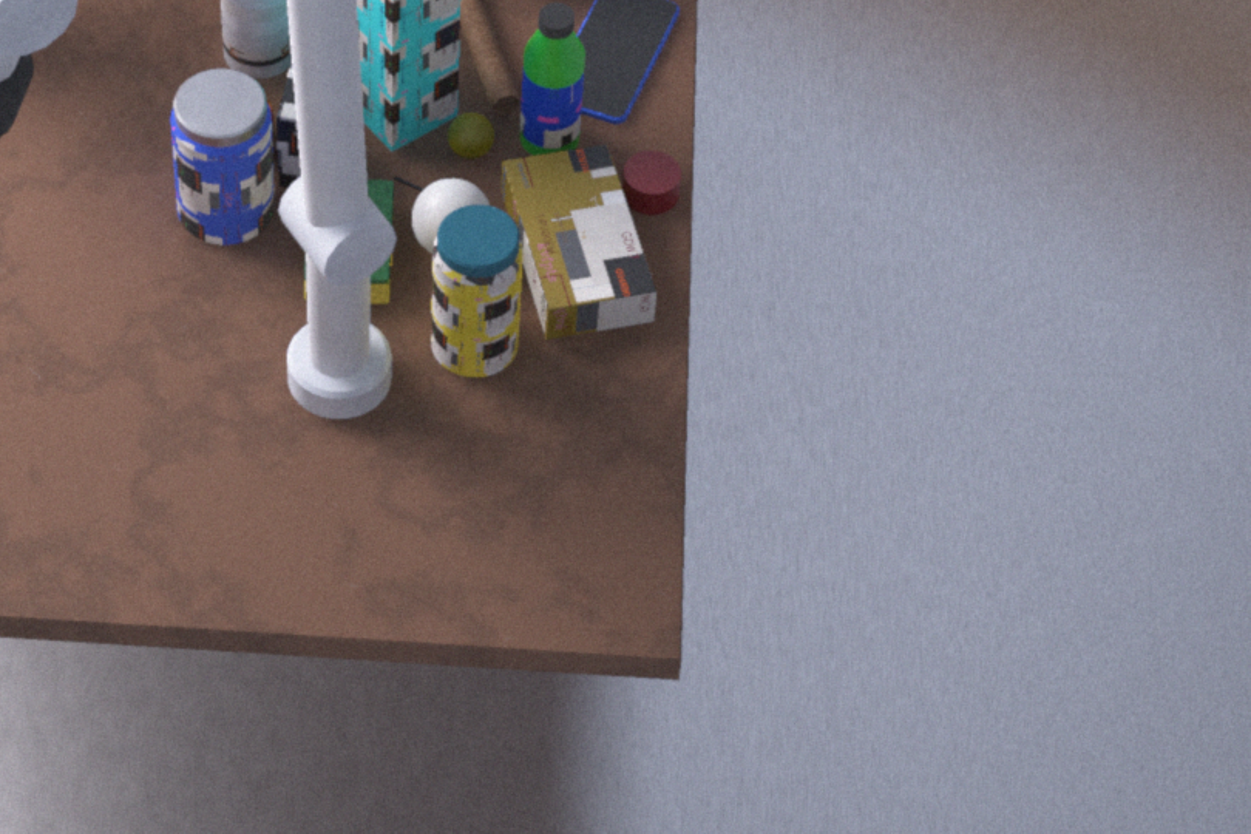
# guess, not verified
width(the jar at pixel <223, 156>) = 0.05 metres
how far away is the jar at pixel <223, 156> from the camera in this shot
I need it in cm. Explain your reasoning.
True size: about 8.1 cm
Opposite edges: (174, 158), (273, 154)
Size in pixels = sqrt((273 - 174)^2 + (158 - 154)^2) = 99 px
Focal length: about 3400 px
Distance = focal length * true size / size in pixels = 3400 * 8.1 / 99 = 278.2 cm
